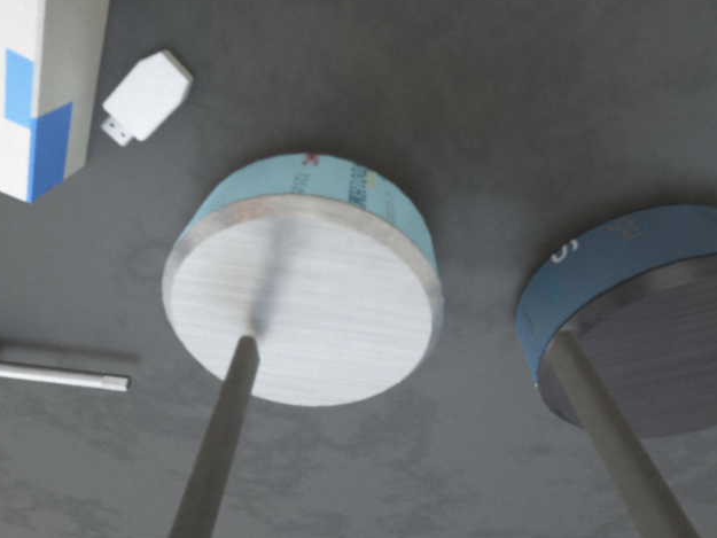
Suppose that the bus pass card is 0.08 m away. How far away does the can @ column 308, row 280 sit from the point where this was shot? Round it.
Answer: 0.11 m.
